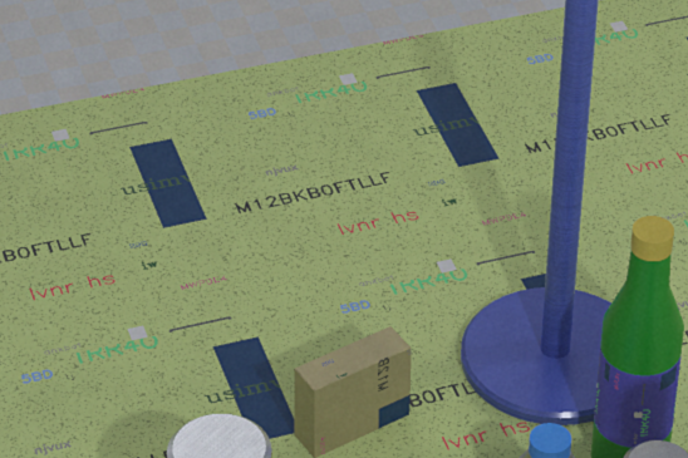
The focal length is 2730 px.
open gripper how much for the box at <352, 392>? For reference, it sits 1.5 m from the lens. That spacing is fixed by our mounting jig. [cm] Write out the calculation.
Distance = 150.0 cm (your figure)
Edges: (295, 417), (410, 366)
Apparent size = sqrt((410 - 295)**2 + (417 - 366)**2) = 126 px
Actual size = distance * apparent size / focal length = 150.0 * 126 / 2730 = 6.9 cm
